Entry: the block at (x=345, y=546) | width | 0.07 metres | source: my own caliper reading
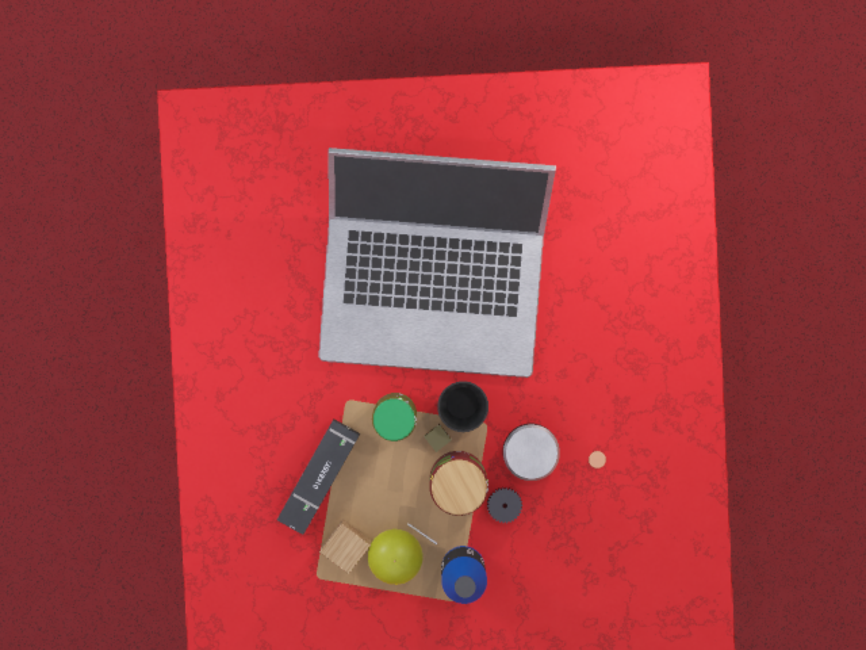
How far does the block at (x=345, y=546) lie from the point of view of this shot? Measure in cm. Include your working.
Physical span ≈ 7.0 cm, as given
Endpoints: (330, 535), (359, 557)
Span in pixels = √((359 − 330)² + (557 − 535)²) = 36 px
Focal length ≈ 2100 px
Distance from the camera = focal length × physical span ÷ span in pixels = 2100 × 7.0 ÷ 36 = 408.3 cm
